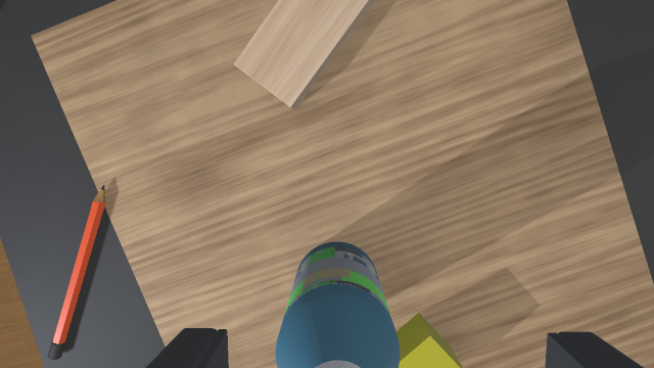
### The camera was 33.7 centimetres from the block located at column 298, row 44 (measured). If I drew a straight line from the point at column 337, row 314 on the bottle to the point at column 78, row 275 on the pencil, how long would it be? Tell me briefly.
I get 28.6 centimetres.

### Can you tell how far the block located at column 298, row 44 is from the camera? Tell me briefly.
You said it's 33.7 centimetres.

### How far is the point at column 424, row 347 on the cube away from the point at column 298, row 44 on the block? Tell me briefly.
Straight line: 28.2 centimetres.

